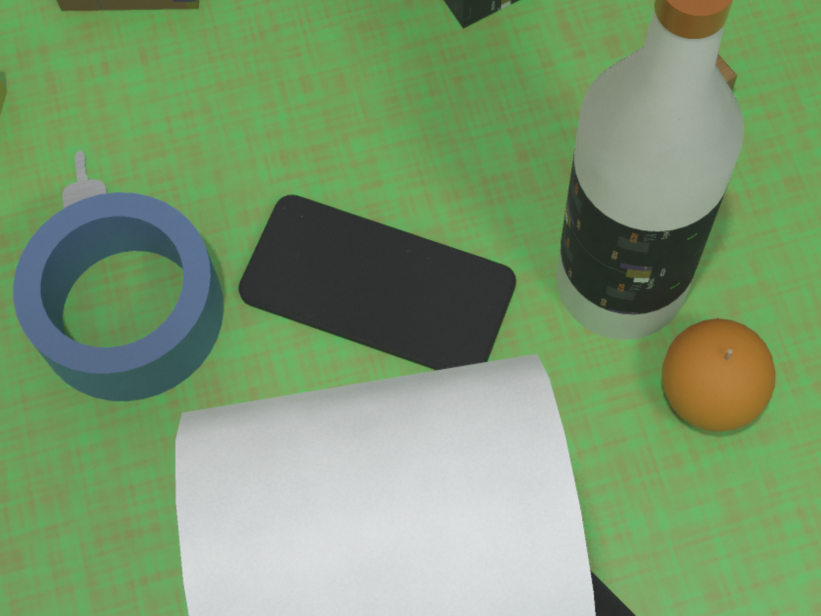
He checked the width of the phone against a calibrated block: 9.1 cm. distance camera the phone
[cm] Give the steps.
Physical size = 9.1 cm (given)
Endpoints: (357, 342), (396, 228)
Apparent size = √((396 − 357)² + (342 − 228)²) = 120 px
Focal length ≈ 1470 px
Depth = focal length × physical size ÷ apparent size = 1470 × 9.1 ÷ 120 = 111.5 cm
